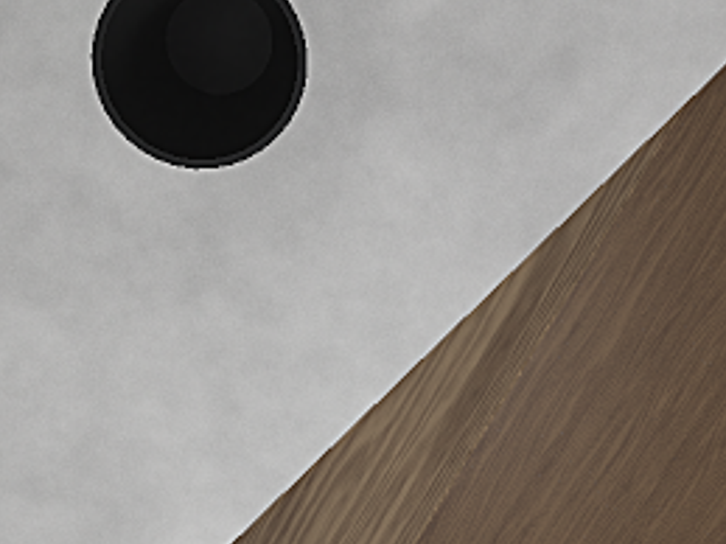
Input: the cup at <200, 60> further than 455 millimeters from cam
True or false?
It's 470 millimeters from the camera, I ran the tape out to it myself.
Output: true
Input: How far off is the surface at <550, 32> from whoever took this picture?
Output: roughly 480 millimeters
